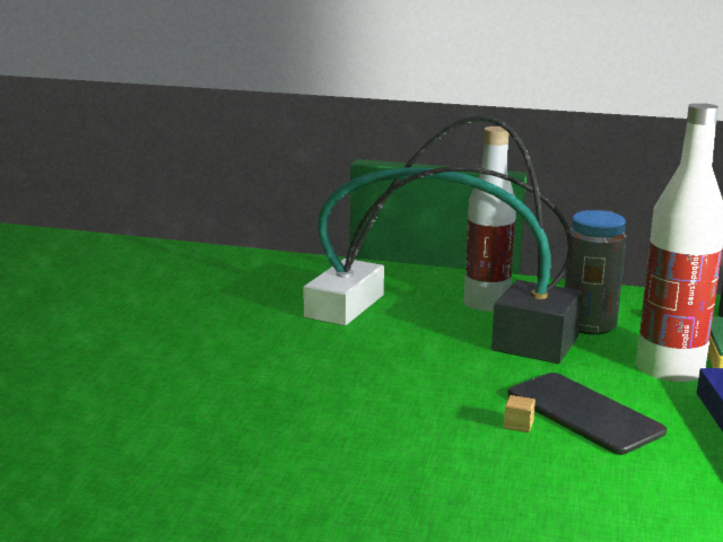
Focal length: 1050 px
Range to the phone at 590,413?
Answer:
1.073 m.
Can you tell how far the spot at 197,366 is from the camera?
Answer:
1.185 m.
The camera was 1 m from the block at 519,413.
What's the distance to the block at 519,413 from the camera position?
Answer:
1 m.
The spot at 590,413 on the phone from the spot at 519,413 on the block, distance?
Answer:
0.078 m.
